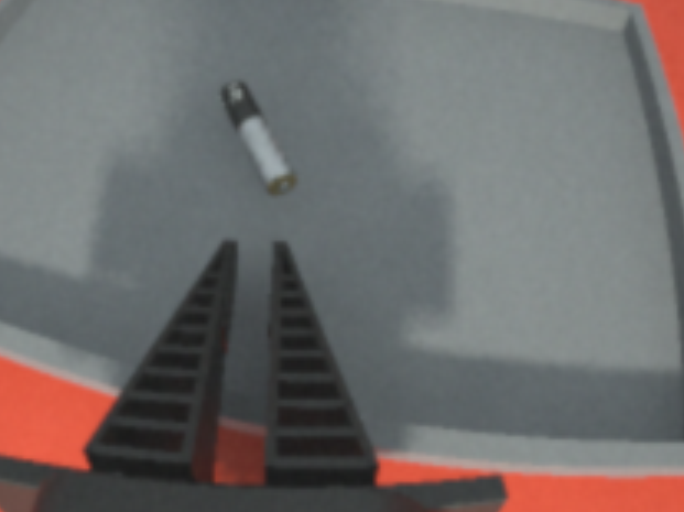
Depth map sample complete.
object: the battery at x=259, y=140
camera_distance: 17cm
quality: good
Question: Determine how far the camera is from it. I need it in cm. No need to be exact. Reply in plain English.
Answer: The answer is 17cm.

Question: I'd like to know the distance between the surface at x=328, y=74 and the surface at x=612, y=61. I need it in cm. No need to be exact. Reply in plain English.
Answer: 12cm

